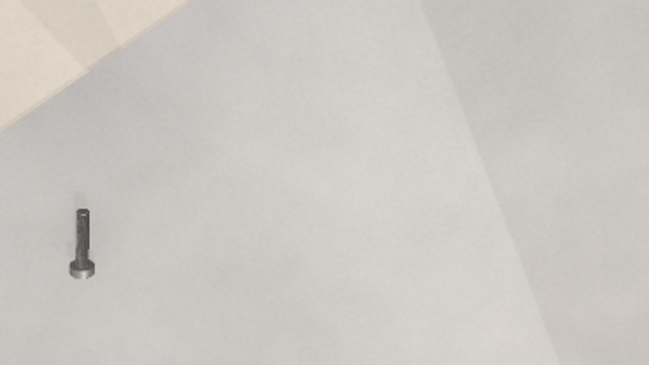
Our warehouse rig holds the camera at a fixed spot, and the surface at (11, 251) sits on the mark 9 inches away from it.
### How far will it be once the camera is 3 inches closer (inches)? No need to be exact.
6 inches

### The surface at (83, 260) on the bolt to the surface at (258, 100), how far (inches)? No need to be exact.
3 inches

